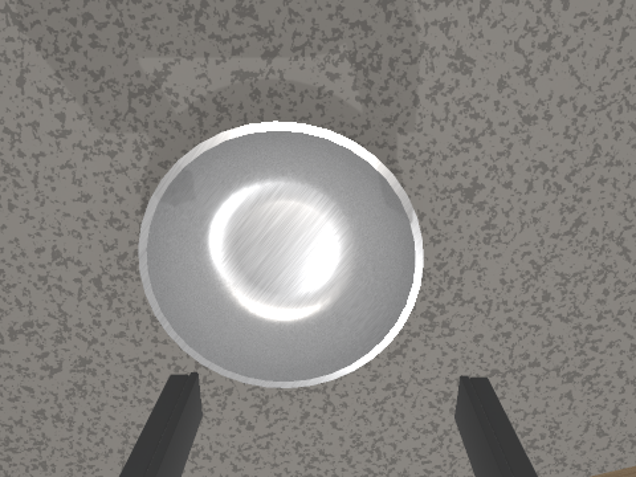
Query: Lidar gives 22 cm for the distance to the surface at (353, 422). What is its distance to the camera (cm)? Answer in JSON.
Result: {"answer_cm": 22}
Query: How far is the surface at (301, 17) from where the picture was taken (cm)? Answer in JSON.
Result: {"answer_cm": 16.6}
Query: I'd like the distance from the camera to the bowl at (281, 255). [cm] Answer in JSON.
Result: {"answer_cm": 19}
